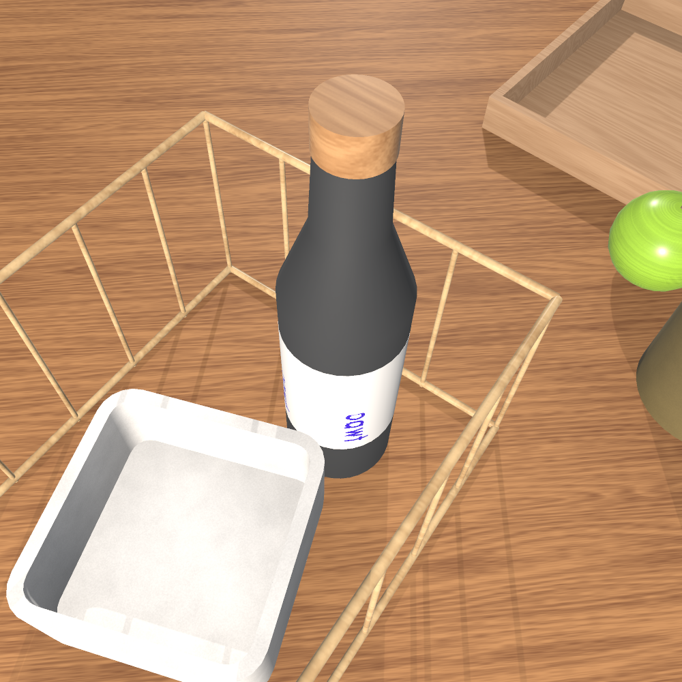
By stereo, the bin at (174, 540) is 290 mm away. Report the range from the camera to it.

The depth is 290 mm.

